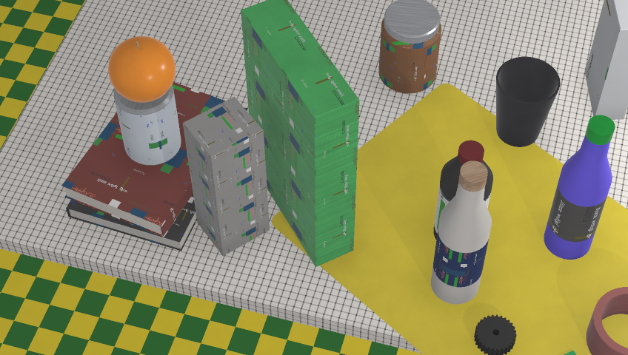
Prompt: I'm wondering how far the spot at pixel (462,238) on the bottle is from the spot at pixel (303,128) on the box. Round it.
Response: 0.2 metres.

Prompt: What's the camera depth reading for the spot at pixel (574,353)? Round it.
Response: 1.4 metres.

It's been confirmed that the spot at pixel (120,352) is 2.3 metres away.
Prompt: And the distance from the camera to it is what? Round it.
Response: 2.3 metres.

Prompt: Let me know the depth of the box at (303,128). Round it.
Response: 1.3 metres.

